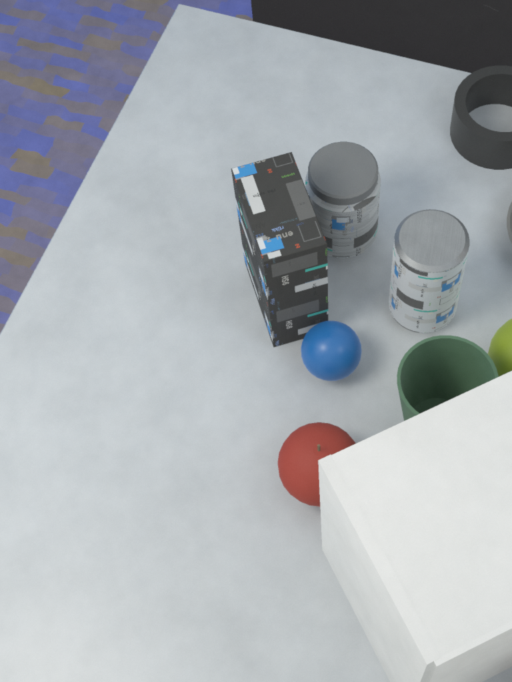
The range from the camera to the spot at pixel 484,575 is 70.3 centimetres.
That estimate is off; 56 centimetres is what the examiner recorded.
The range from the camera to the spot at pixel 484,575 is 56 centimetres.
